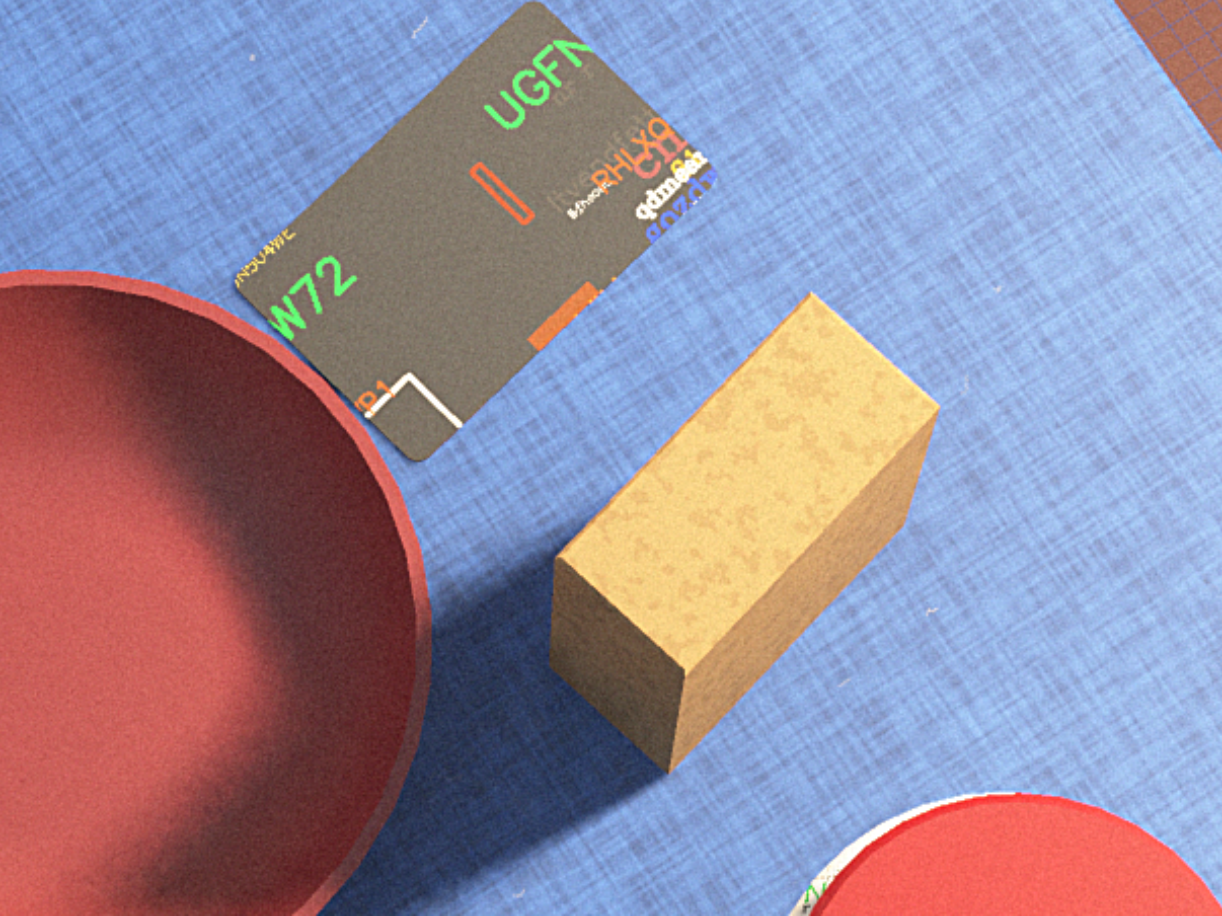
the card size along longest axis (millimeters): 86
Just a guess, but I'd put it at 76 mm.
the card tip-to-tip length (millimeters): 86
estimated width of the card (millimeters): 53
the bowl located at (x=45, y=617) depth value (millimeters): 1140
